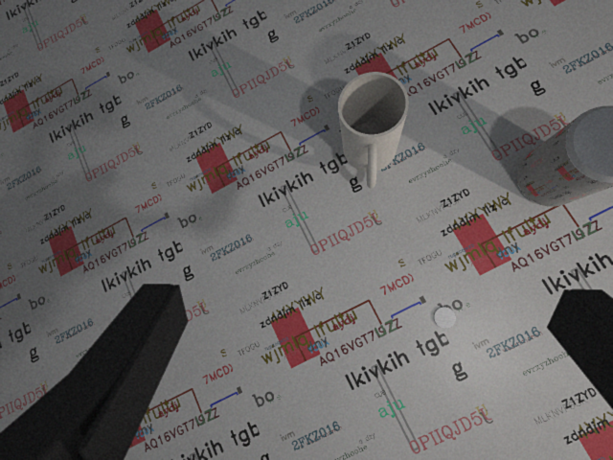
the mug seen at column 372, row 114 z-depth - 17 inches
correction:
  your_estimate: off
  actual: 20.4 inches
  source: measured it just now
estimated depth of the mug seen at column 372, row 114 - 20.4 inches
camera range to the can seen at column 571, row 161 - 14.7 inches
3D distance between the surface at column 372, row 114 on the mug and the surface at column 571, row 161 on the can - 10.3 inches
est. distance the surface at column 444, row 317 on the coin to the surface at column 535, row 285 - 5.3 inches
